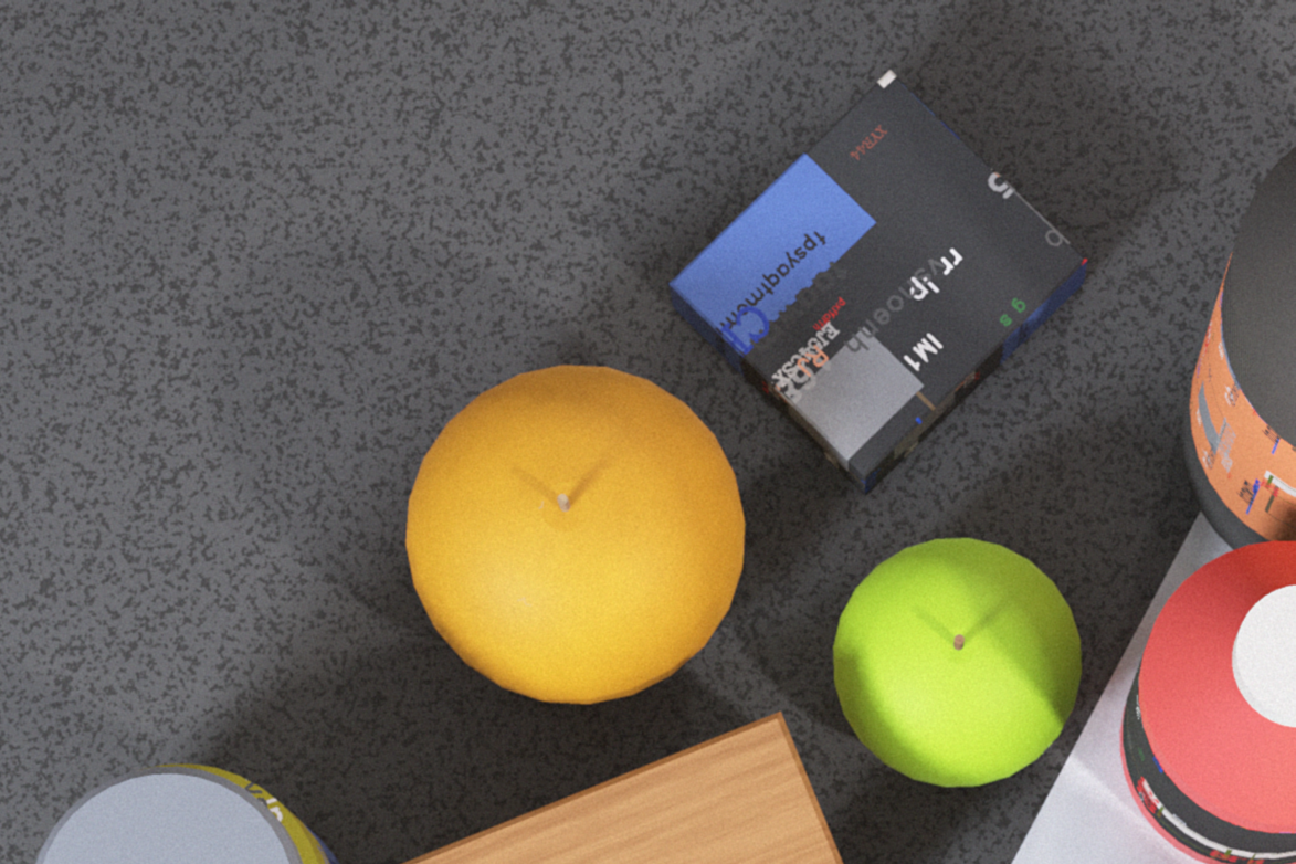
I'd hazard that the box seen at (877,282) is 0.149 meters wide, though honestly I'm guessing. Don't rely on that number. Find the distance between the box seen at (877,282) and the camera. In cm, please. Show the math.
Physical span ~ 8.2 cm
Endpoints: (762, 394), (993, 169)
Span in pixels = sqrt((993 - 762)**2 + (394 - 169)**2) = 322 px
Focal length ~ 4710 px
Depth = focal length * physical span / span in pixels = 4710 * 8.2 / 322 = 119.9 cm
